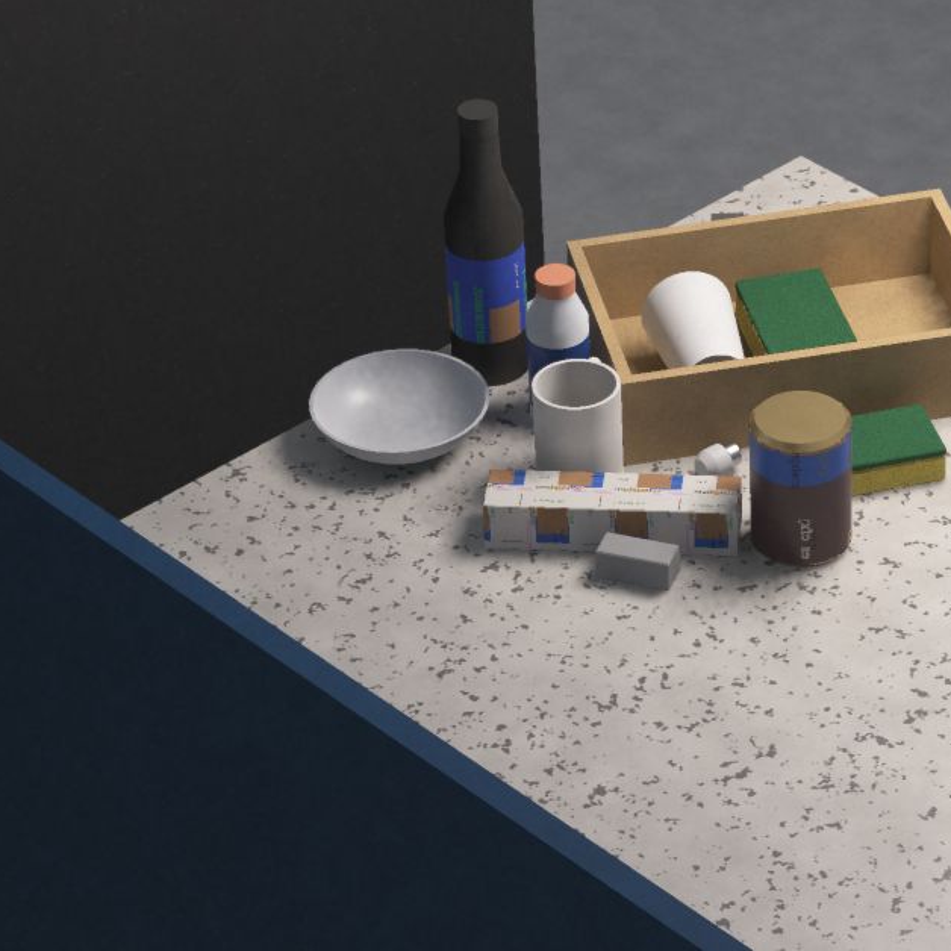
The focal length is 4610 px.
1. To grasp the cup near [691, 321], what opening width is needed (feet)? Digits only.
0.2
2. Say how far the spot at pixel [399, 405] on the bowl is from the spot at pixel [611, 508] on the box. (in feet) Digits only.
0.8
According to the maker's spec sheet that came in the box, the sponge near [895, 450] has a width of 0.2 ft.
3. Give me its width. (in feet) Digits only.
0.2
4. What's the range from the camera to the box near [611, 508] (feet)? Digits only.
10.1
